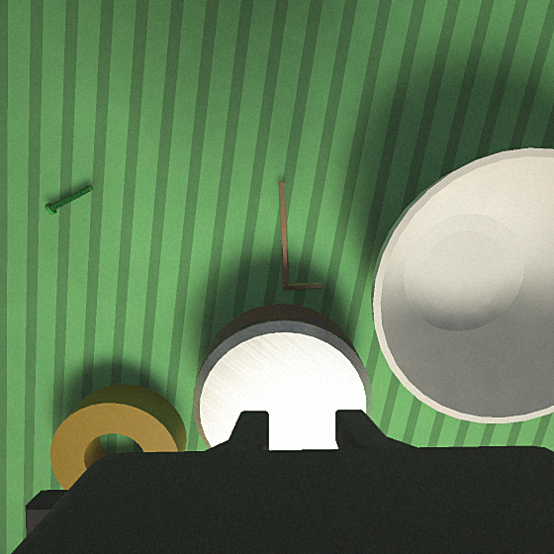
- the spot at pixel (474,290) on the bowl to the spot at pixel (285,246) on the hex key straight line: 100 mm
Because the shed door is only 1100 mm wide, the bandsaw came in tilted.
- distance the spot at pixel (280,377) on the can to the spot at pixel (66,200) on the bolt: 132 mm
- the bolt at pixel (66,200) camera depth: 187 mm
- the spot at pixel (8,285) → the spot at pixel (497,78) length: 260 mm
